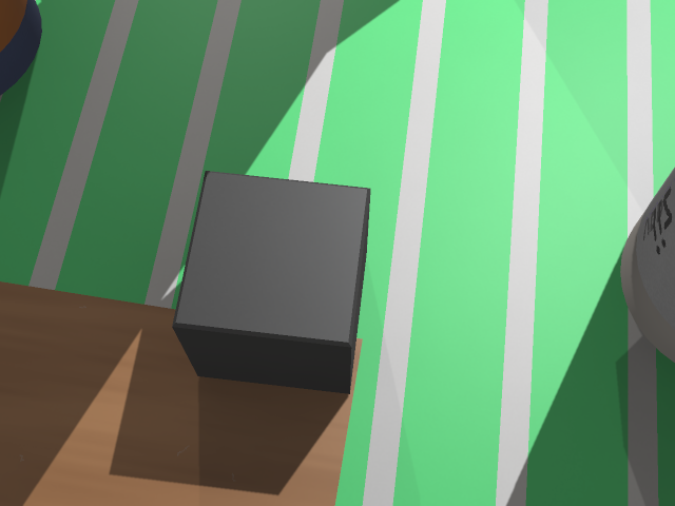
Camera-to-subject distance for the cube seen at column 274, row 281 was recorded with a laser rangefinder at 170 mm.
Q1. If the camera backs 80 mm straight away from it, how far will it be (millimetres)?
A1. 250 mm

